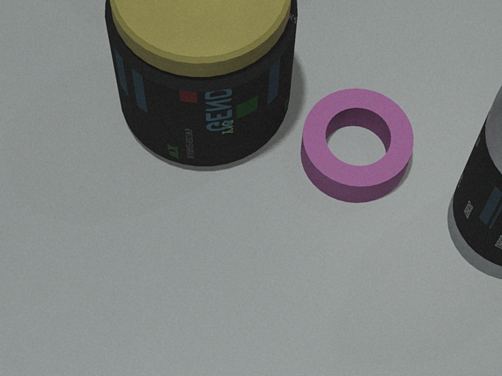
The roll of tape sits 0.548 m from the camera.
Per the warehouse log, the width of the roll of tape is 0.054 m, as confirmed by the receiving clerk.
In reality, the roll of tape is 0.054 m wide.
